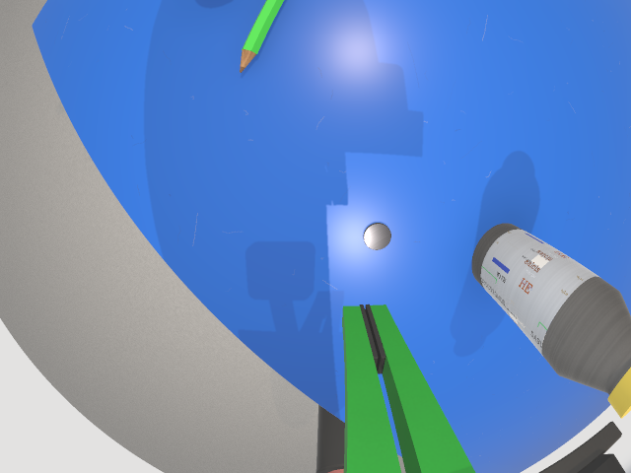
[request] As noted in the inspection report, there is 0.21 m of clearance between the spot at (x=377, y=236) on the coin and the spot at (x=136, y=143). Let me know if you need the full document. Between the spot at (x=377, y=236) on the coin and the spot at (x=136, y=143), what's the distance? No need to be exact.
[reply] 0.21 m.
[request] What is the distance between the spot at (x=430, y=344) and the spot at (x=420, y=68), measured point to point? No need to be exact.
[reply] 0.25 m.
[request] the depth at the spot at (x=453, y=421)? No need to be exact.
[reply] 0.29 m.
